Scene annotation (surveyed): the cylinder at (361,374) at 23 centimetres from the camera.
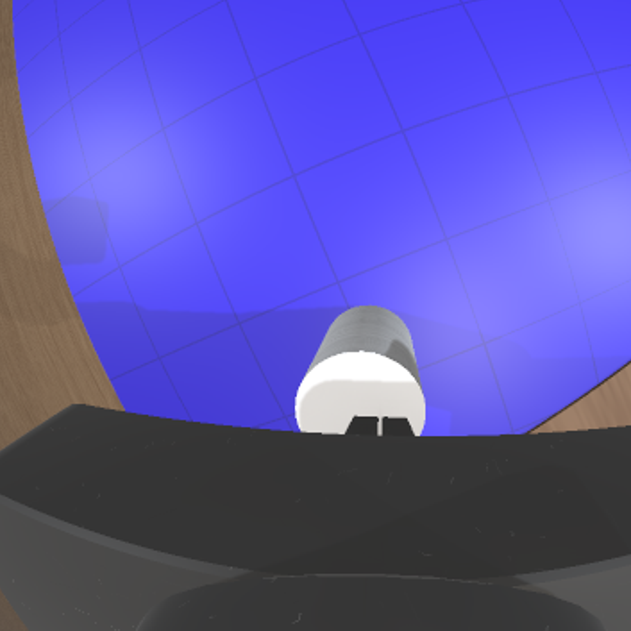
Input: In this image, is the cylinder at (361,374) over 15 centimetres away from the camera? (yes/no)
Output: Yes.
